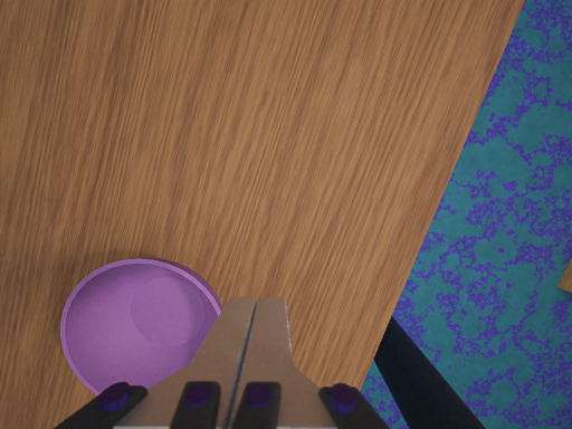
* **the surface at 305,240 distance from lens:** 18.3 centimeters
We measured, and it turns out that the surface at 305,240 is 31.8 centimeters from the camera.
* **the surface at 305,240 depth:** 31.8 centimeters
